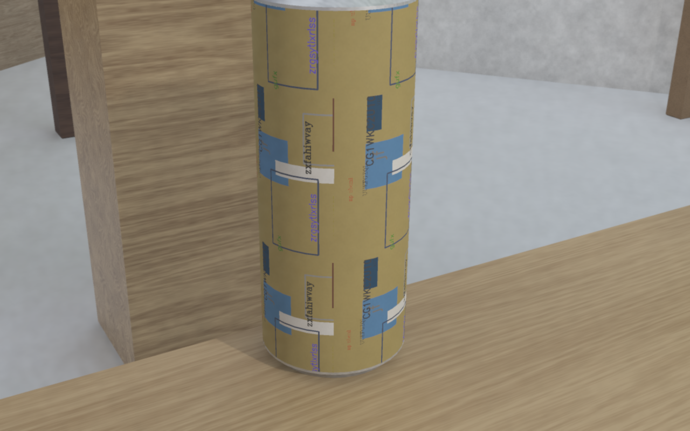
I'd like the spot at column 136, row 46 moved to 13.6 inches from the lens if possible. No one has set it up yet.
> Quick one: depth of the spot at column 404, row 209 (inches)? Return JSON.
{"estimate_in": 11.3}
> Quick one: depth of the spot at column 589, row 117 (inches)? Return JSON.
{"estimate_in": 118.8}
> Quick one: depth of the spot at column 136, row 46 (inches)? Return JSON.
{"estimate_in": 51.1}
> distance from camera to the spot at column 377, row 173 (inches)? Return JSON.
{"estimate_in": 10.6}
